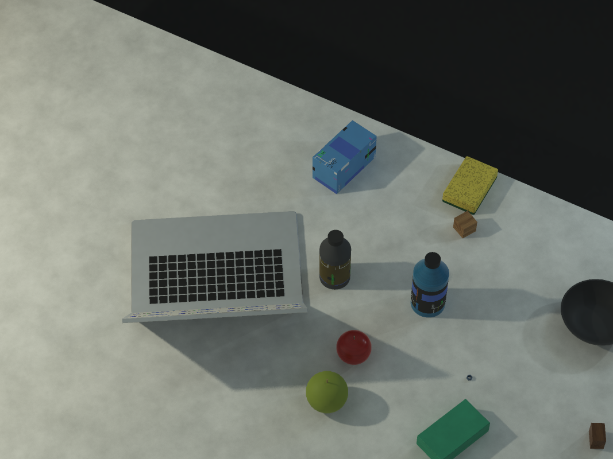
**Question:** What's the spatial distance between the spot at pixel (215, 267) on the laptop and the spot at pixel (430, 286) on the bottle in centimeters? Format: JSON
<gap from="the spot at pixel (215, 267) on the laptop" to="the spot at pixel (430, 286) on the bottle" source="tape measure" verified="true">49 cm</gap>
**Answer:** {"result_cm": 49}

